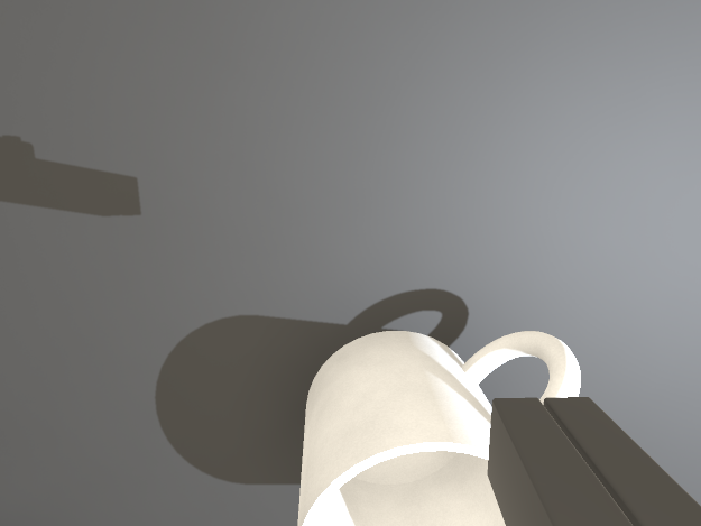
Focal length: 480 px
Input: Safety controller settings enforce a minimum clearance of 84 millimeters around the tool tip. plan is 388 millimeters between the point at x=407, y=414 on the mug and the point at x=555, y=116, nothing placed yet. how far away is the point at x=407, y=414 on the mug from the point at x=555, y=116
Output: 137 millimeters
